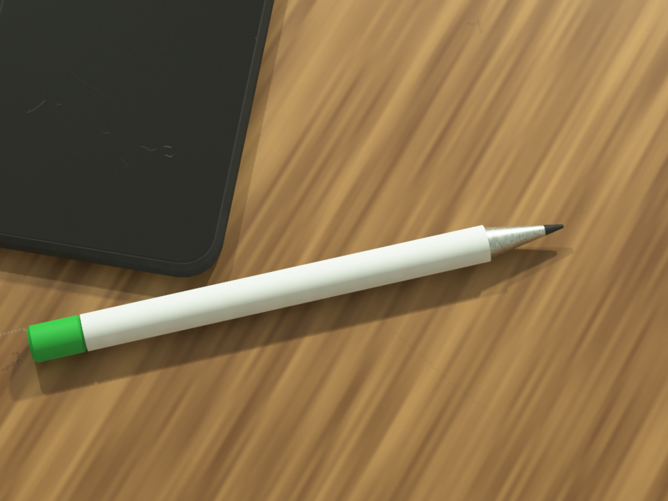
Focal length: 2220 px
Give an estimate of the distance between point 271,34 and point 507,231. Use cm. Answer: Roughly 9.1 centimeters
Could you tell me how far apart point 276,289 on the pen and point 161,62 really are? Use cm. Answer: Roughly 7.5 centimeters
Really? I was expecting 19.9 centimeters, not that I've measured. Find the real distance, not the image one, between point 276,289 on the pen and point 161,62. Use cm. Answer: Roughly 7.5 centimeters
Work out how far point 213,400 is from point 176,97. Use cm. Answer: Roughly 8.6 centimeters
